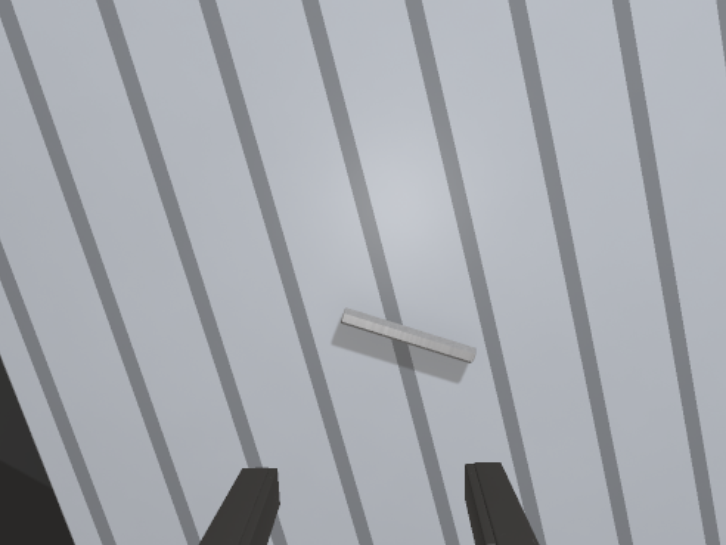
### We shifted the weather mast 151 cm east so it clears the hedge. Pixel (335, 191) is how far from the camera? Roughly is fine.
About 23 cm.

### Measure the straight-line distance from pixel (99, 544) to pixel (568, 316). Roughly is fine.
About 24 cm.

